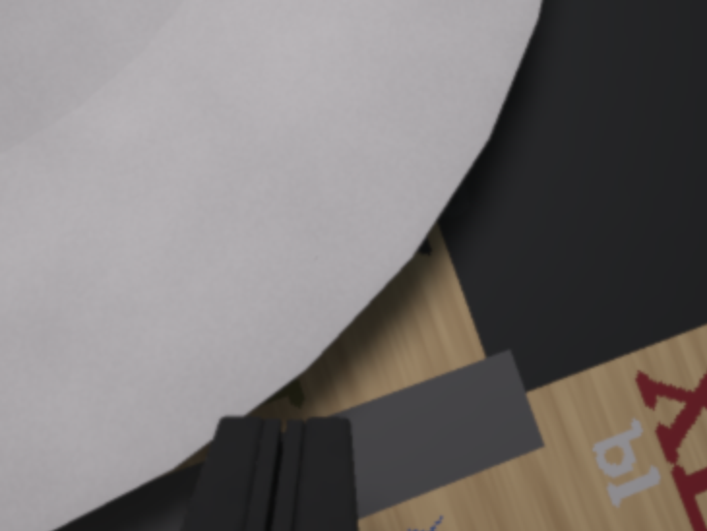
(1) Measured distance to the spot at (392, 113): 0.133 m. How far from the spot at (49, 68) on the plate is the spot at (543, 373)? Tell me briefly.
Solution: 0.096 m
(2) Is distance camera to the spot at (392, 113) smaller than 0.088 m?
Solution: no
